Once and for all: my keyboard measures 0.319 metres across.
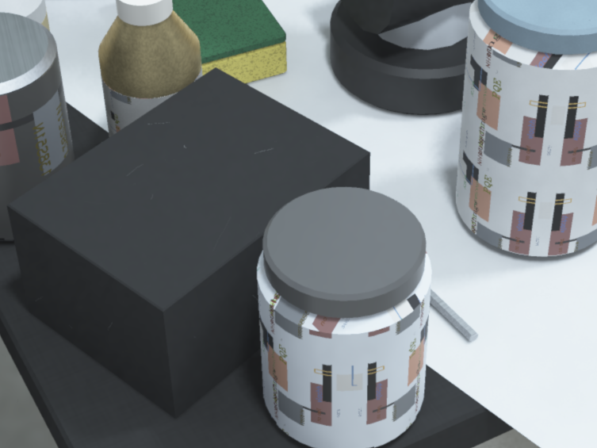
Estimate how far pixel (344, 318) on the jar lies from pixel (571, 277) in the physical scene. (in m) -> 0.196
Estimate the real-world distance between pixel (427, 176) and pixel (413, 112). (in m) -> 0.054
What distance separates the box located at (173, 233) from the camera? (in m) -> 0.714
